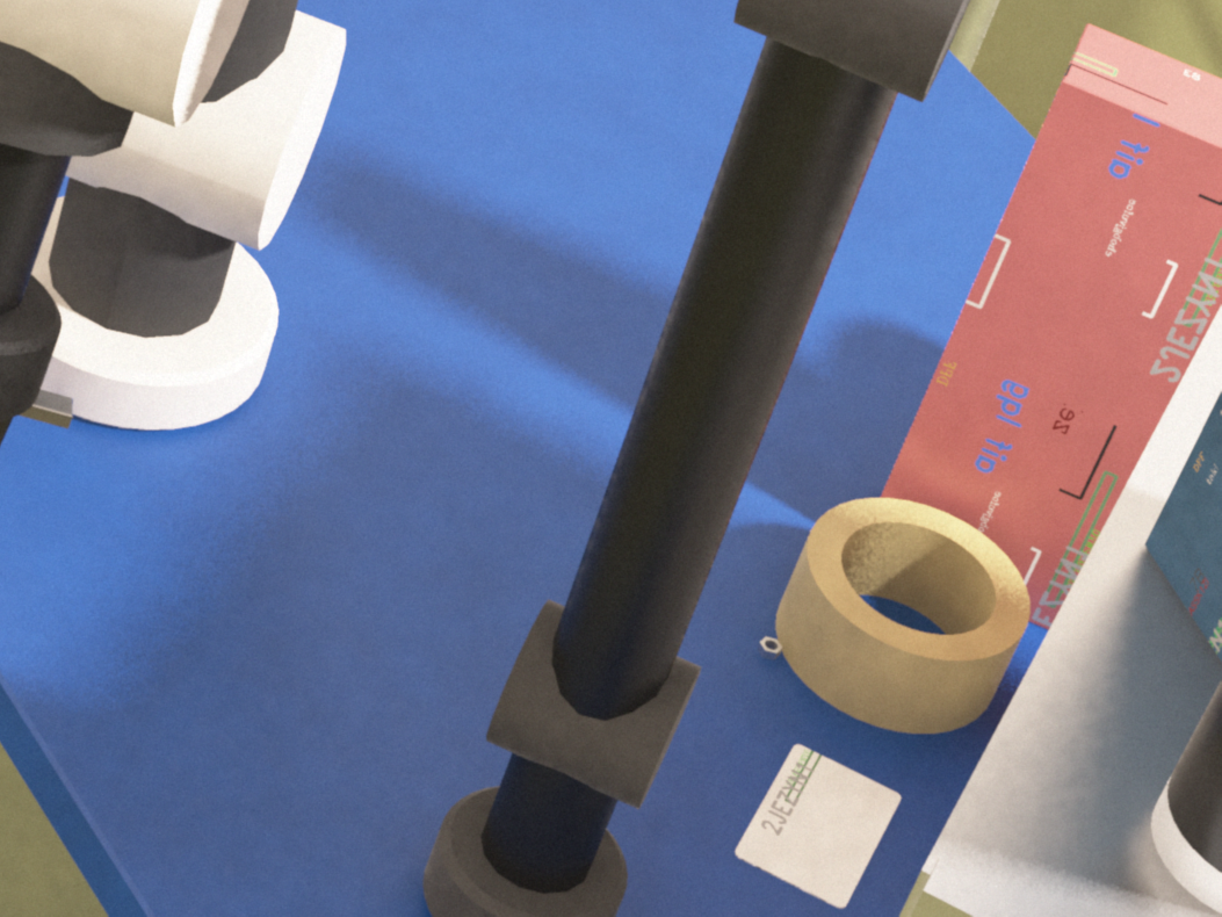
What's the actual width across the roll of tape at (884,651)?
0.11 meters wide.
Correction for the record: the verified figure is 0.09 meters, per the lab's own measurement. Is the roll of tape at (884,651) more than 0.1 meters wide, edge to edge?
No
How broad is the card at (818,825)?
0.04 meters wide.
